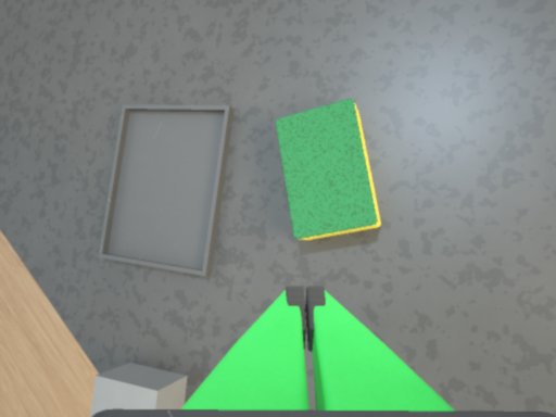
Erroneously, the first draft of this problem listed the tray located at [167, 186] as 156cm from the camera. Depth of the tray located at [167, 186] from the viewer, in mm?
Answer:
It's about 413 millimeters away.
